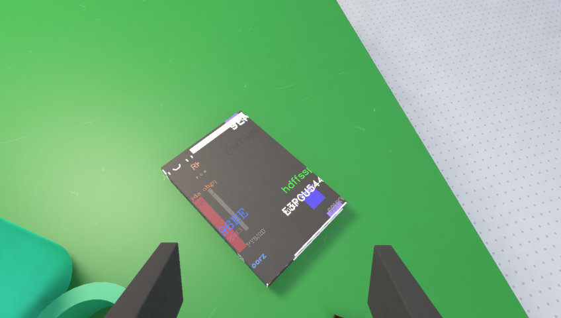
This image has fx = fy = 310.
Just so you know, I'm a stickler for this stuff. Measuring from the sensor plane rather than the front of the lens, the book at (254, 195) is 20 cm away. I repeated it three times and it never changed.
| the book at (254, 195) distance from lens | 20 cm |
